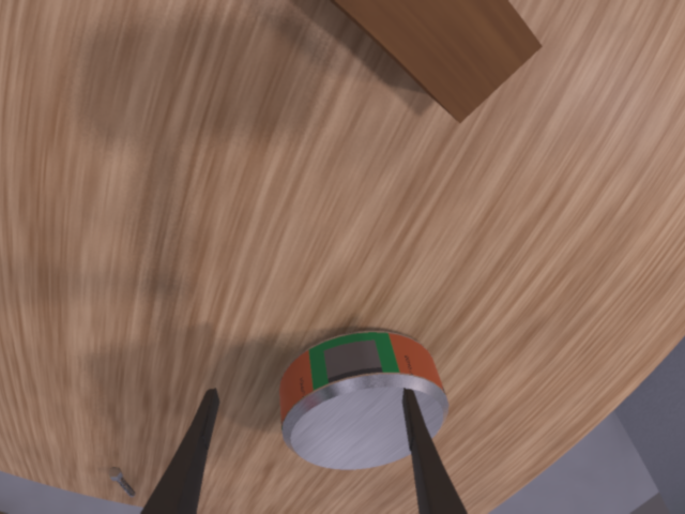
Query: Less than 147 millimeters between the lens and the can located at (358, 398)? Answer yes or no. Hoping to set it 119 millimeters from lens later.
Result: no
